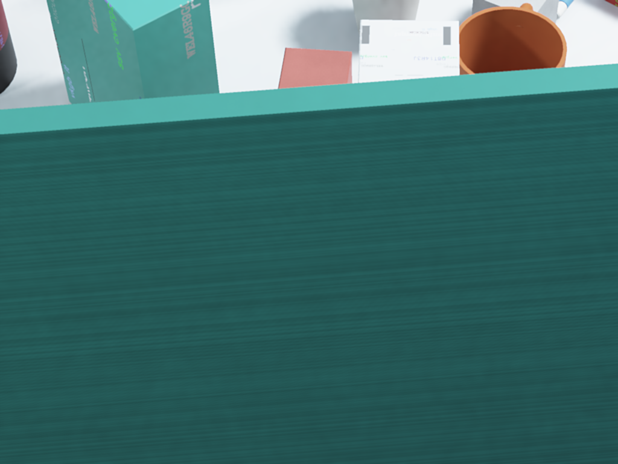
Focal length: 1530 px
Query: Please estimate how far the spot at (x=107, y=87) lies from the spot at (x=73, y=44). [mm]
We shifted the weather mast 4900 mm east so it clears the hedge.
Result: ~47 mm
